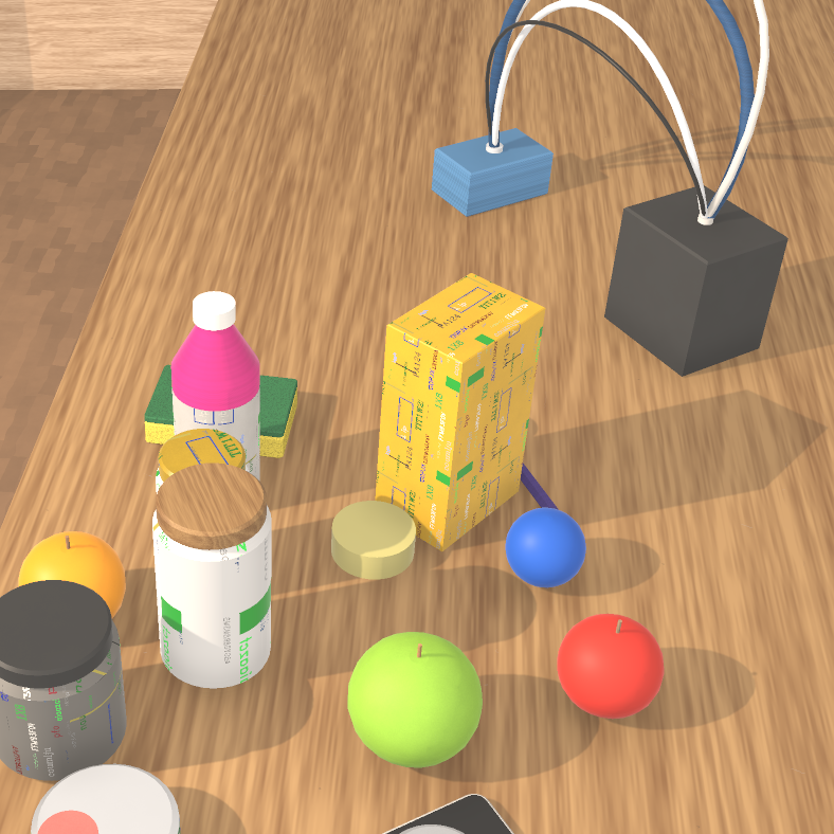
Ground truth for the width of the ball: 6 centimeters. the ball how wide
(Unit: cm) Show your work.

True size = 6.0 cm, as given
Answer: 6.0 cm
